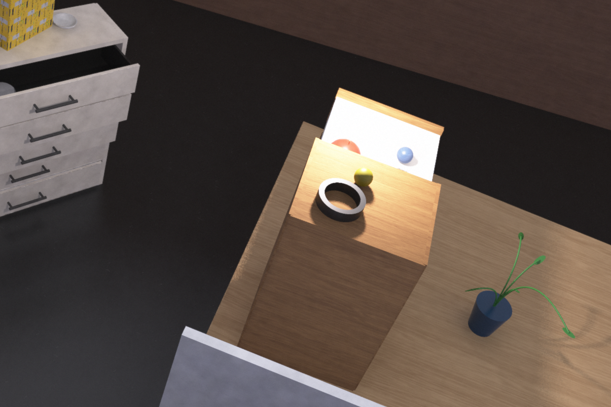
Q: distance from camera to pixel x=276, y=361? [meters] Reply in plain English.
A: Roughly 2.07m.
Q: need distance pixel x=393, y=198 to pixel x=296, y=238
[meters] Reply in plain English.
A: Somewhere around 0.23m.
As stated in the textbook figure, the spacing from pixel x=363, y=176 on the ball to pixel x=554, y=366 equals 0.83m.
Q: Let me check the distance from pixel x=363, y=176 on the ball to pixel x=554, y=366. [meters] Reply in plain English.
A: Straight line: 0.83m.
